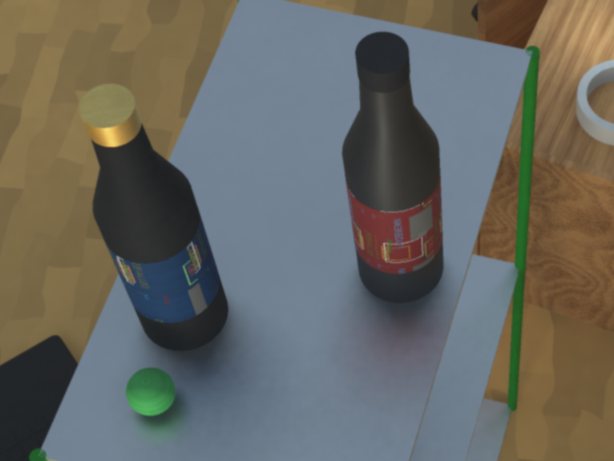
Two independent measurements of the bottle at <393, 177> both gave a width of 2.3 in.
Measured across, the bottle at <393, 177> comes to 2.3 in.
